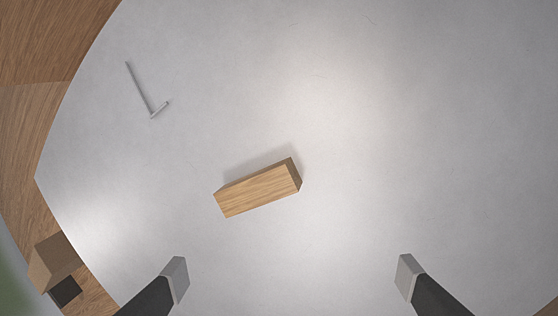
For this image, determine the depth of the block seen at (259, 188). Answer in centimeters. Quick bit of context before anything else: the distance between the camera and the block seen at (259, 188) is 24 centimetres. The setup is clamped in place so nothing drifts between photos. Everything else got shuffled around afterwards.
24 cm.
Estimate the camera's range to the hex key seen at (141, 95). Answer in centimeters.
About 27.4 cm.
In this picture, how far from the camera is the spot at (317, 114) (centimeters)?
About 23.9 cm.
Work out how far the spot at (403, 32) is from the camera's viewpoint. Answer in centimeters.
About 20.2 cm.
